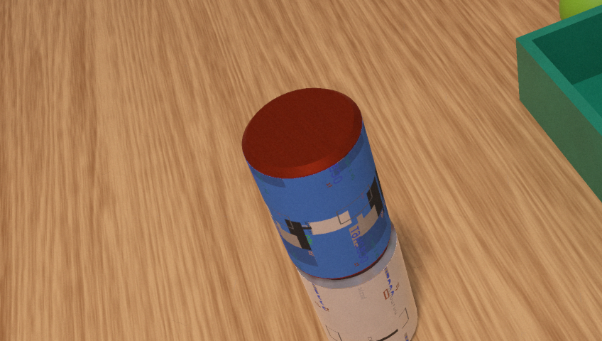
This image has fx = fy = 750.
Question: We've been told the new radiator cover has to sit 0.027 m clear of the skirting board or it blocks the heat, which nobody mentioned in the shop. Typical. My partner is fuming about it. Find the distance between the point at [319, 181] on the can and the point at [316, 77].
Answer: 0.408 m

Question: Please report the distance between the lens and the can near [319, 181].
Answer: 0.425 m or so.

